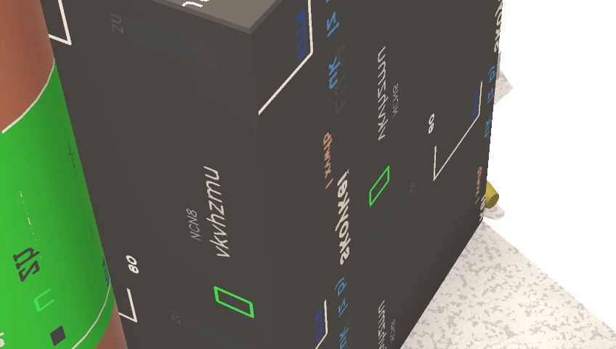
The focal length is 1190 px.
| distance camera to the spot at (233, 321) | 358 mm |
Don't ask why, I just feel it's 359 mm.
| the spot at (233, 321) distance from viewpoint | 358 mm |
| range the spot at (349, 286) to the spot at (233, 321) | 47 mm |
